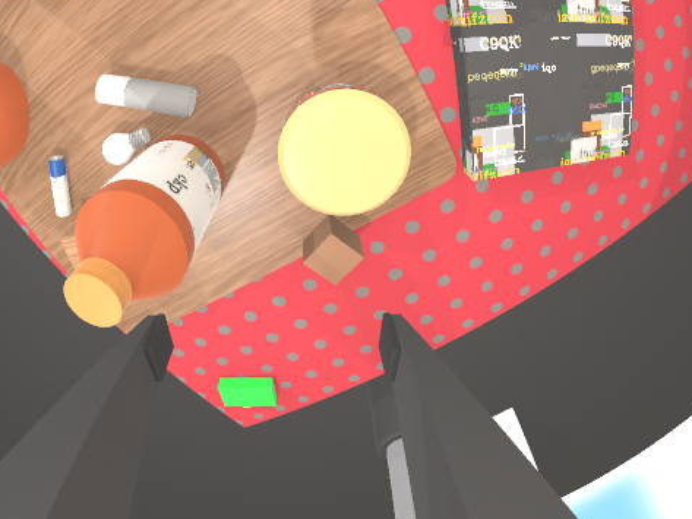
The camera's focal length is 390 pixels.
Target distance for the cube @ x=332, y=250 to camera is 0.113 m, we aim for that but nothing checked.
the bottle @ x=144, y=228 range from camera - 0.162 m.
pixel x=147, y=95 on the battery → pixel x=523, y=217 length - 0.309 m.
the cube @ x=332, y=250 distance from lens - 0.274 m.
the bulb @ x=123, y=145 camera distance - 0.227 m.
